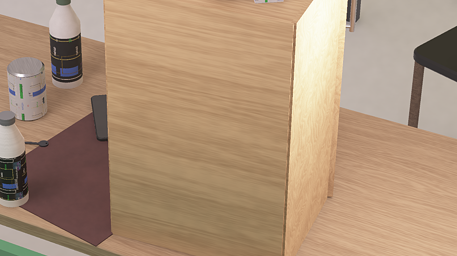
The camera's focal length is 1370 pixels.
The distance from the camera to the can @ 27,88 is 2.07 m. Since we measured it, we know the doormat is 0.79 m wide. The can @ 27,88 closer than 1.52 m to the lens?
no

